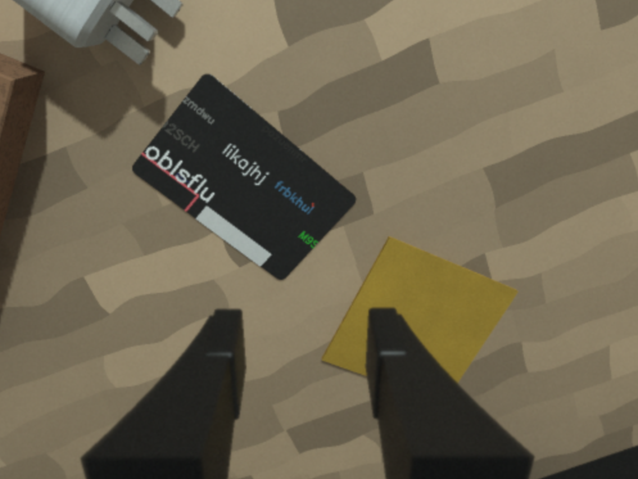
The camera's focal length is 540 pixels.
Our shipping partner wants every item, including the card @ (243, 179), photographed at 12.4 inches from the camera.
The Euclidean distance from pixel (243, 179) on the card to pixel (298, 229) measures 1.3 inches.
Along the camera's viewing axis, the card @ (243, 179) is 9.3 inches out.
